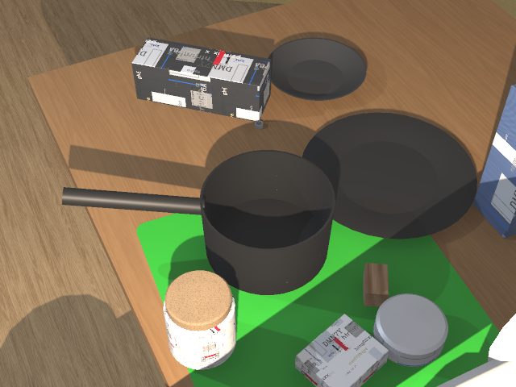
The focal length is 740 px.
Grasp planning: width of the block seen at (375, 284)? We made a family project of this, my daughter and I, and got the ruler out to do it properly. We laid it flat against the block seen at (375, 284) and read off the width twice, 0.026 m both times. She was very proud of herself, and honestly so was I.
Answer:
0.026 m wide.
